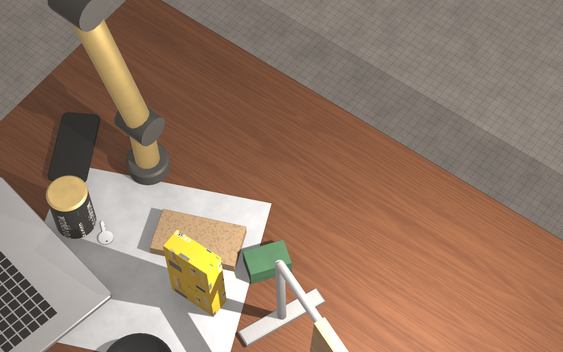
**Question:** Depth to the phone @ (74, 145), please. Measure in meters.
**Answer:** About 2.3 m

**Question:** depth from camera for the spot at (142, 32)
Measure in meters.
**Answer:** About 2.4 m

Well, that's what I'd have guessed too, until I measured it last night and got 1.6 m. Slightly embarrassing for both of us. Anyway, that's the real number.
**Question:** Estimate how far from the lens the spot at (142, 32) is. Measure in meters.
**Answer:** 1.6 m

